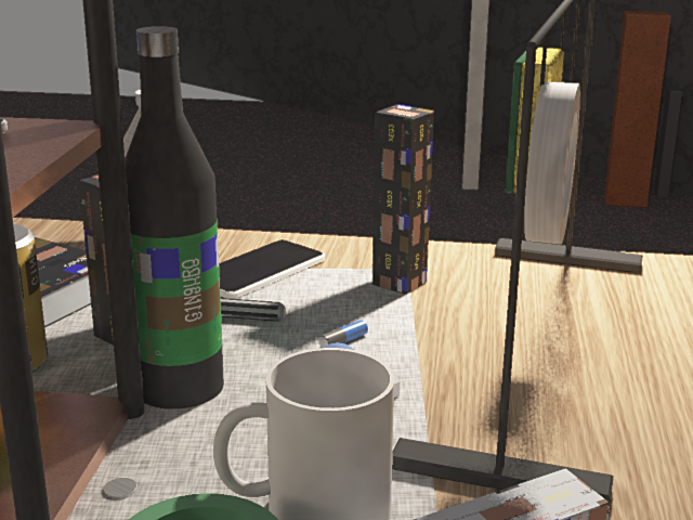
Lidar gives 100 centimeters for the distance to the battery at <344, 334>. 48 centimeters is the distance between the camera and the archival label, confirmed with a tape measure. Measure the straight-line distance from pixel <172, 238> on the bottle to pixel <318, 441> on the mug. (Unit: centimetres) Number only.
23.7
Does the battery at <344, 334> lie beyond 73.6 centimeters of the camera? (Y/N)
Y
